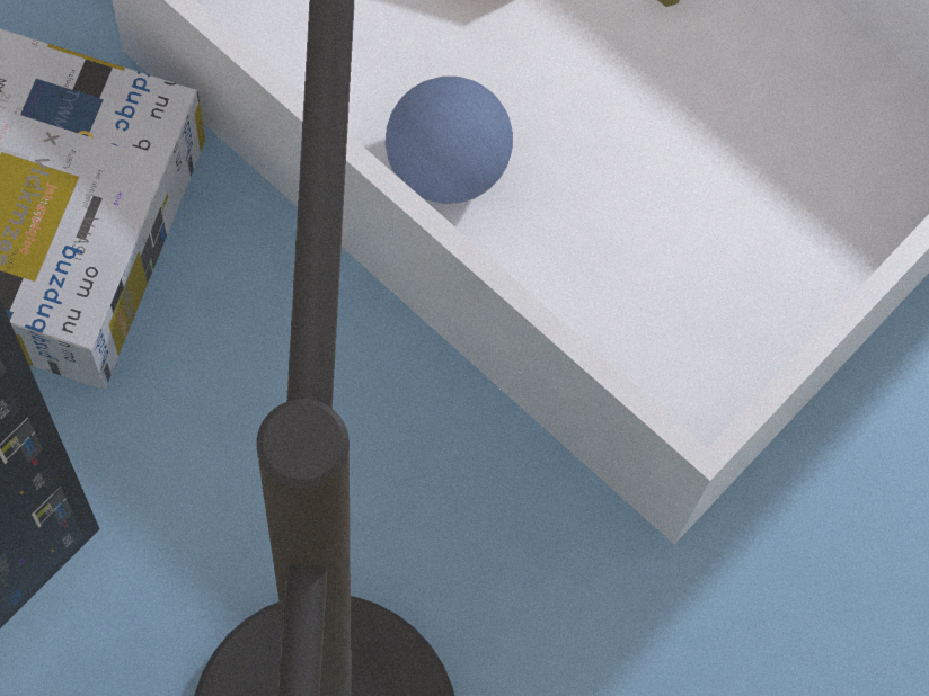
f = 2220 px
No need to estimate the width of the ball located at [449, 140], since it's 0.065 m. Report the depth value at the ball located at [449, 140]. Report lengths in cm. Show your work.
Actual span ≈ 6.5 cm, as given
Endpoints: (386, 140), (512, 140)
Span in pixels = 512 − 386 = 126 px
Distance = focal length × actual span / span in pixels = 2220 × 6.5 / 126 = 114.5 cm
